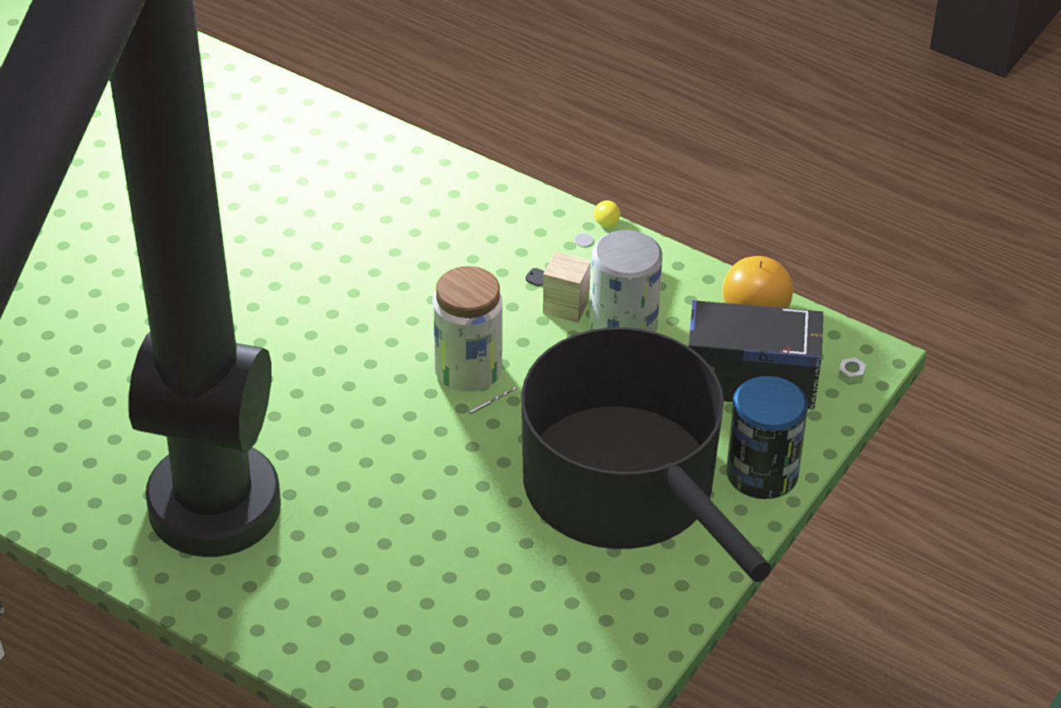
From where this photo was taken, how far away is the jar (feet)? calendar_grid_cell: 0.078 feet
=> 8.3 feet
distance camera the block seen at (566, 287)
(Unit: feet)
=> 8.7 feet
